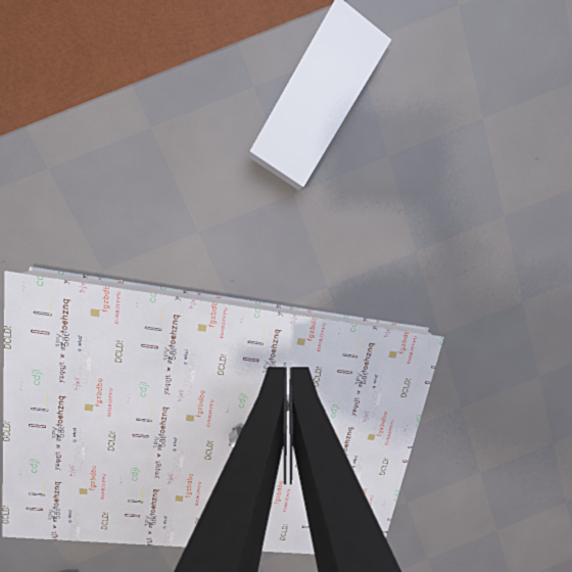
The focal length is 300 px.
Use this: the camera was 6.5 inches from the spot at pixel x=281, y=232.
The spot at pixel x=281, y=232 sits 6.5 inches from the camera.
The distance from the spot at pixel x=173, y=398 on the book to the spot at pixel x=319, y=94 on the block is 6.7 inches.
